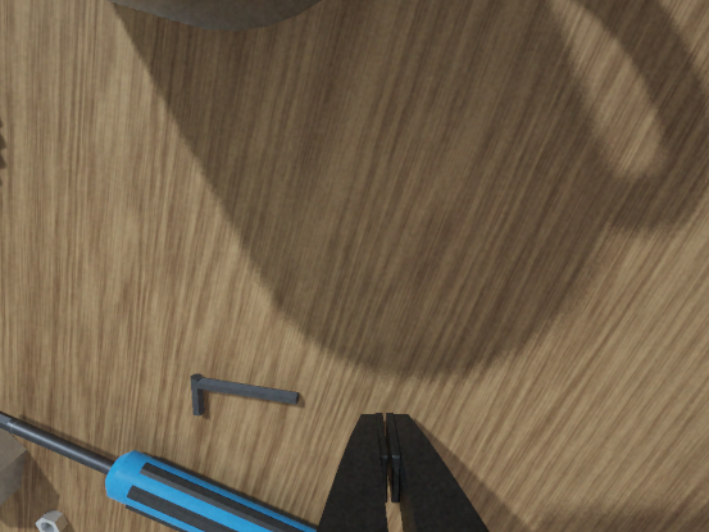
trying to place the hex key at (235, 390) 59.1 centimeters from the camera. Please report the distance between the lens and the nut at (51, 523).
About 18.5 centimeters.
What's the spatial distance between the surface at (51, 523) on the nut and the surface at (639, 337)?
About 22.3 centimeters.
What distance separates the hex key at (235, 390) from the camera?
About 15 centimeters.
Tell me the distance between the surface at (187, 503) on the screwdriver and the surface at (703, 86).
About 18.4 centimeters.
